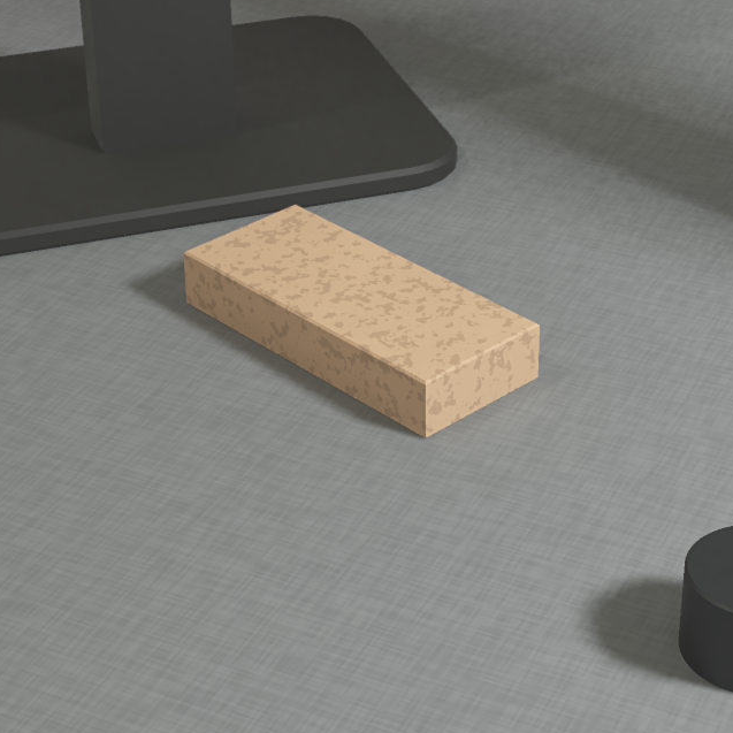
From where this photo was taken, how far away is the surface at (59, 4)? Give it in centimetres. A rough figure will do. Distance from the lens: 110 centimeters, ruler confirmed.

110 centimeters

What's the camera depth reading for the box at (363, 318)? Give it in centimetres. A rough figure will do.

76 centimeters

